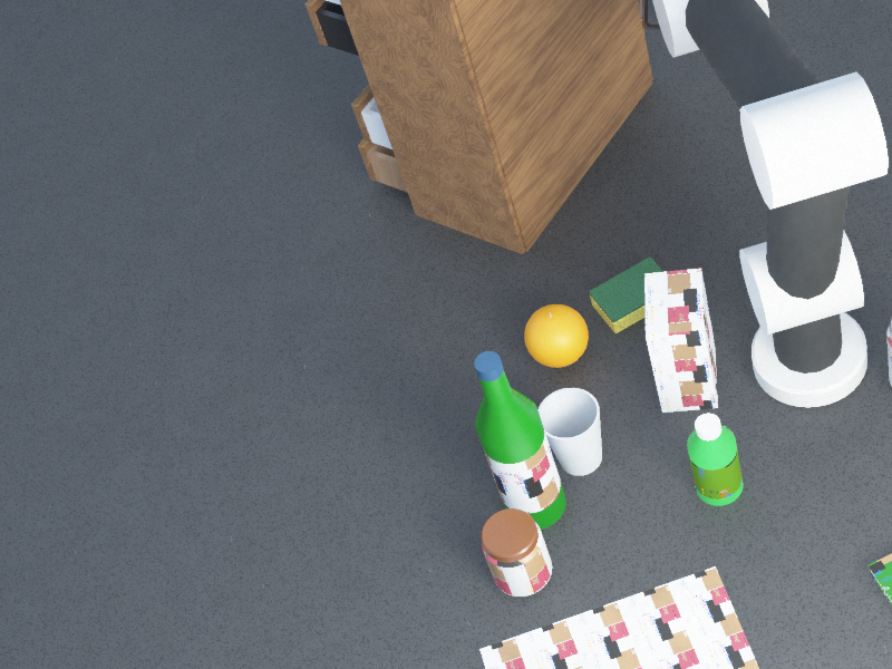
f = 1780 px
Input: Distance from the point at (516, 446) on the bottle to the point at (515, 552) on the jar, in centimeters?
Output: approx 13 cm
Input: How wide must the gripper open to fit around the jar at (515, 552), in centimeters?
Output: Around 7 cm, I'd say.
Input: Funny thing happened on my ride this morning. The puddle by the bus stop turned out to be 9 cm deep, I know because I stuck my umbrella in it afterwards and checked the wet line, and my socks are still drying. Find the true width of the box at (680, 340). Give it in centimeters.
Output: I'd say 9 cm.
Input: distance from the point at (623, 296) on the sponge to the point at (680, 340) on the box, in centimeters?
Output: I'd say 23 cm.
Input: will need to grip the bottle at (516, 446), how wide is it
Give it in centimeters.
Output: Something like 7 cm.
